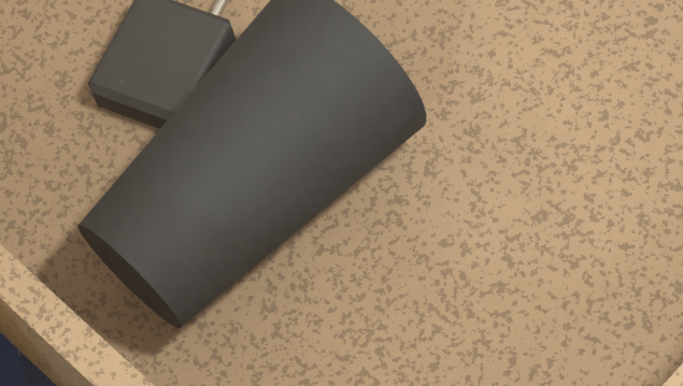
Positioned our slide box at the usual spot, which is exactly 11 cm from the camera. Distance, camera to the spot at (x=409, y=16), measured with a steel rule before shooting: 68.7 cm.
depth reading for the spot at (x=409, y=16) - 68.7 cm
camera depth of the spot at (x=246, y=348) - 63.9 cm
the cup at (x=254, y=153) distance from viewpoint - 60.1 cm
